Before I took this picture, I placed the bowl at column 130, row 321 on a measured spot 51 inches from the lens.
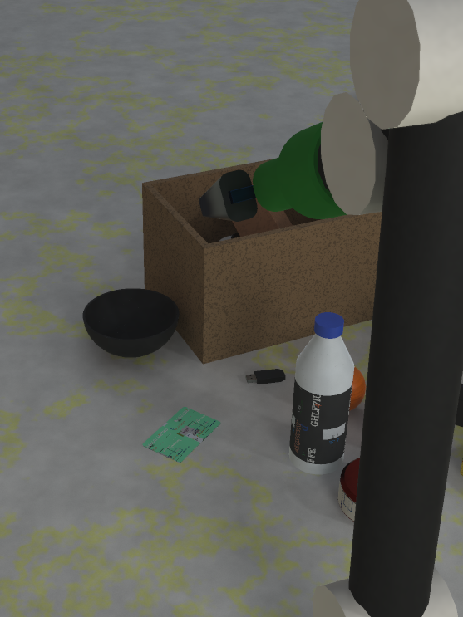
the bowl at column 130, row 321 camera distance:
51 inches
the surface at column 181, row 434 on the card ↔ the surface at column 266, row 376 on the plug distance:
6 inches
